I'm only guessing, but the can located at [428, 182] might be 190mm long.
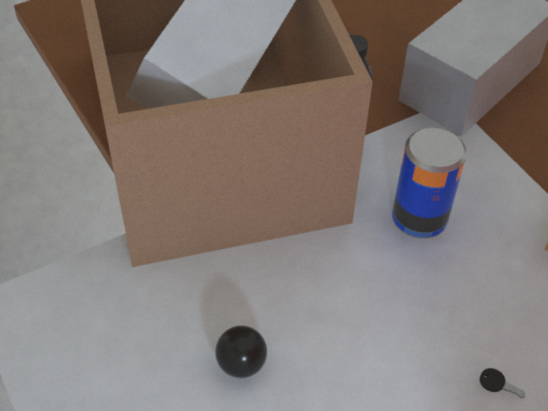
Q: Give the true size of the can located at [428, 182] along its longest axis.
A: 131mm
